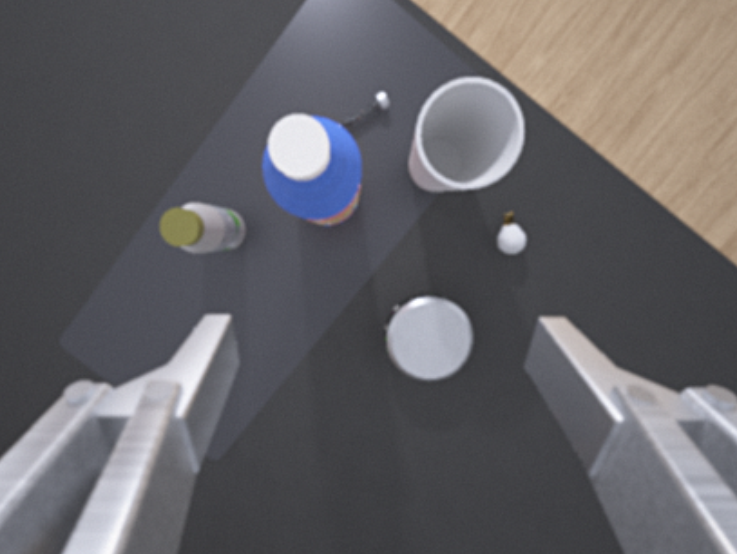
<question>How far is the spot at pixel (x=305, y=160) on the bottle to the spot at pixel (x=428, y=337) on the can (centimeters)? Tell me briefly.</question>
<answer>24 centimetres or so.</answer>
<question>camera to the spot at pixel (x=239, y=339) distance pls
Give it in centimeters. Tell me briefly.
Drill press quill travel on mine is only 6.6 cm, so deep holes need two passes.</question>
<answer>Somewhere near 40.4 centimetres.</answer>
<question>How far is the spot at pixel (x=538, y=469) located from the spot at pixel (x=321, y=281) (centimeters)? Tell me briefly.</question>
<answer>Just about 32.2 centimetres.</answer>
